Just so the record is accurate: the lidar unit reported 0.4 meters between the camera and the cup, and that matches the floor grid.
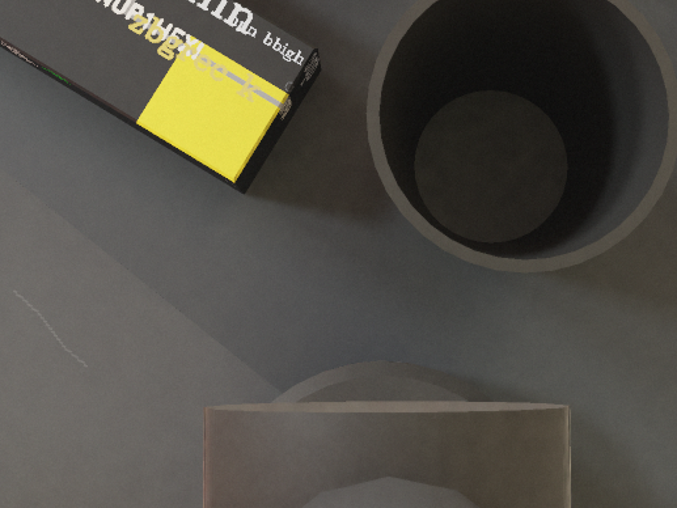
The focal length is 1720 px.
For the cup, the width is 0.06 meters.
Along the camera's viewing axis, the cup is 0.4 meters out.
